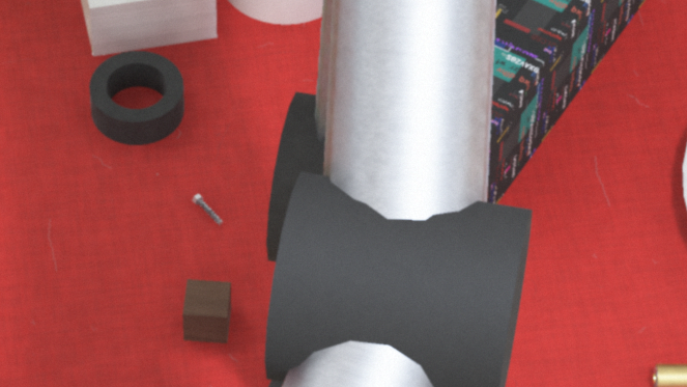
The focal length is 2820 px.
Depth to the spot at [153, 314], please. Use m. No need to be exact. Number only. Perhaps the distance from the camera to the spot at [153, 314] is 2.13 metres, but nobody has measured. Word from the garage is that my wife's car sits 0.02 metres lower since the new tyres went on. 1.41
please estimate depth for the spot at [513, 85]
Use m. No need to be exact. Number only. 1.41
